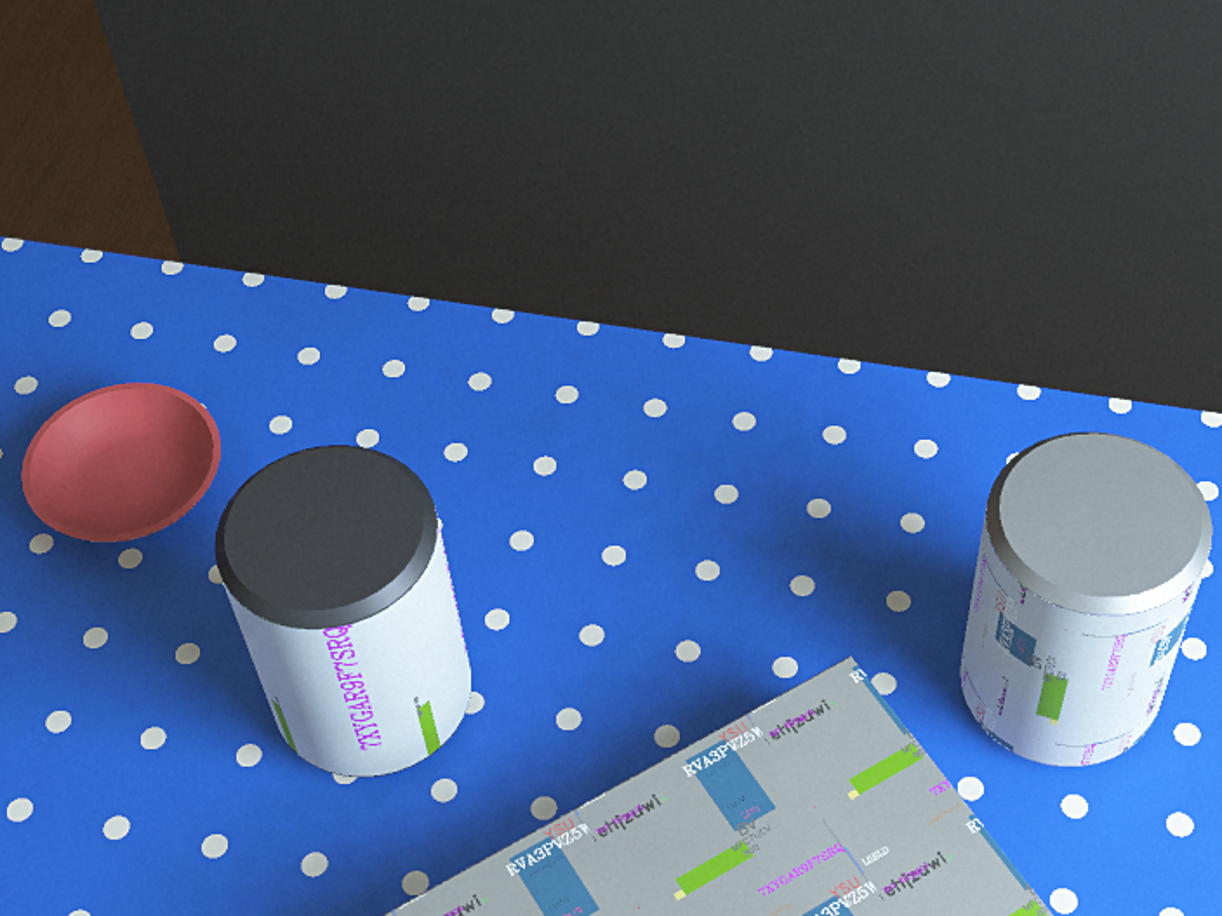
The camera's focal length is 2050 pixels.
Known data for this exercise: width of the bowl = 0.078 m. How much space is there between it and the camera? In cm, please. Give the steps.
Real size = 7.8 cm (from the question)
Endpoints: (31, 508), (211, 418)
Apparent size = √((211 - 31)² + (508 - 418)²) = 201 px
Distance from the camera = focal length × real size / apparent size = 2050 × 7.8 / 201 = 79.6 cm
